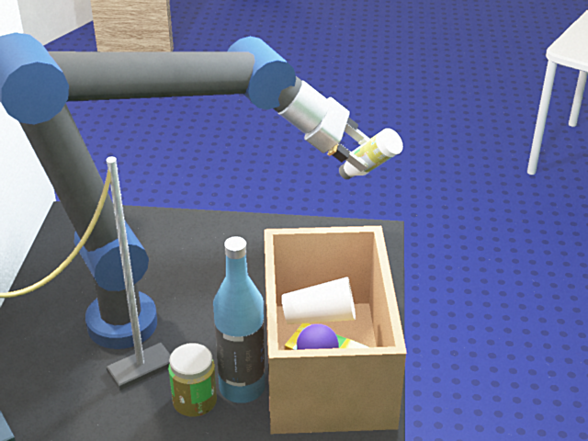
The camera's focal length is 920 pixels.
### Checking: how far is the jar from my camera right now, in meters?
1.41 m

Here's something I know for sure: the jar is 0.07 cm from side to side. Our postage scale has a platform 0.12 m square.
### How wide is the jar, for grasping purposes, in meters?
It looks closer to 0.07 m, so I'd double-check that 0.07 cm.

